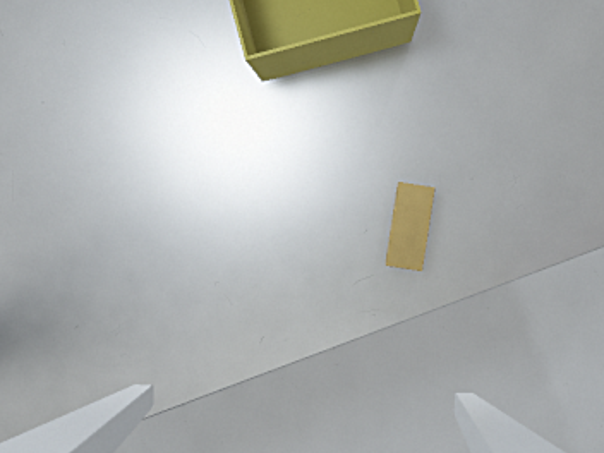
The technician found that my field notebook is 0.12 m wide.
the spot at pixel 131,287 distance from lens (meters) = 0.46
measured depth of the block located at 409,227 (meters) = 0.41
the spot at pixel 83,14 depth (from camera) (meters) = 0.45
